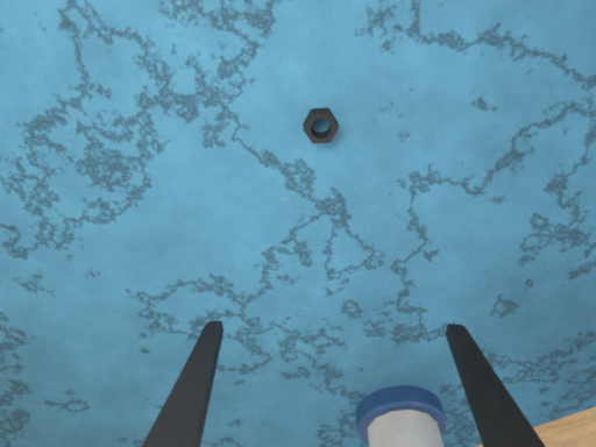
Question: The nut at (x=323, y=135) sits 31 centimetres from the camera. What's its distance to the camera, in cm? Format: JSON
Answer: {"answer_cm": 31}

